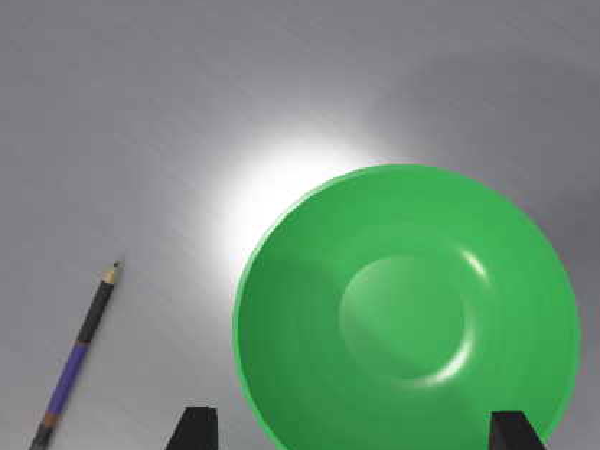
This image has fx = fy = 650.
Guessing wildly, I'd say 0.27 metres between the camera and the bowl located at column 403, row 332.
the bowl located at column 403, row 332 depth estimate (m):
0.35
